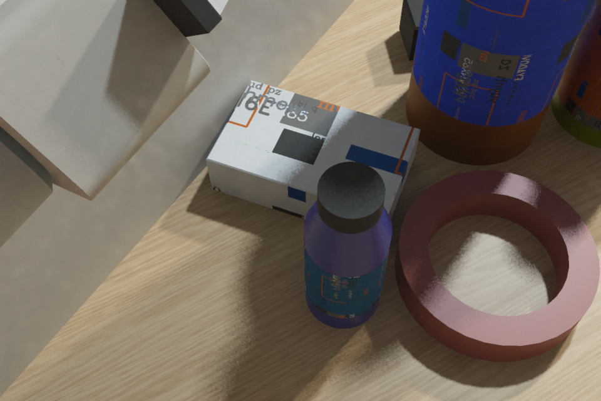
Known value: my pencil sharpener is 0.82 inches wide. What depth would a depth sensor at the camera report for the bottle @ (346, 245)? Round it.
It's 13 inches away.

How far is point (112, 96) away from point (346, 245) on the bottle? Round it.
They're about 7 inches apart.

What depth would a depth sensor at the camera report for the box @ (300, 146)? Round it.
16 inches or so.

